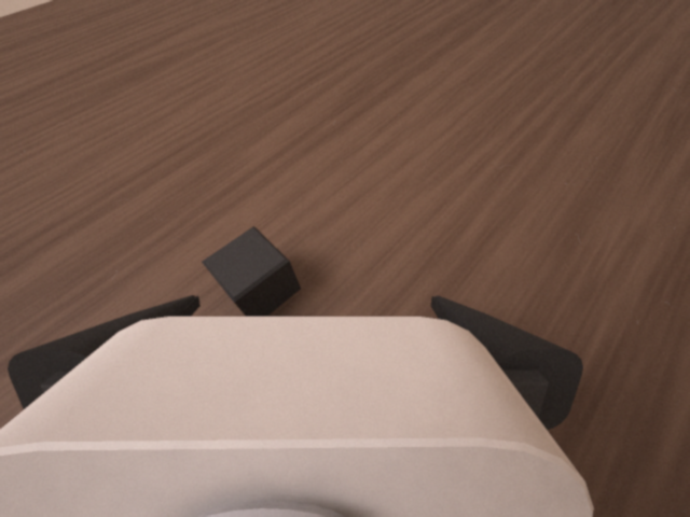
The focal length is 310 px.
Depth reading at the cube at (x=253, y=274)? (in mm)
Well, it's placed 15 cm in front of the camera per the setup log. 150
